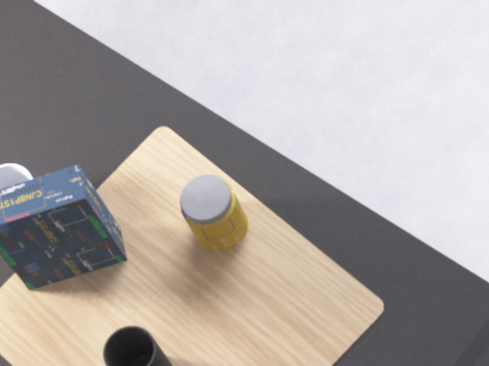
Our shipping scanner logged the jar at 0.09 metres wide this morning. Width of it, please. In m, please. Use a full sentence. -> In reality, the jar is 0.09 metres wide.
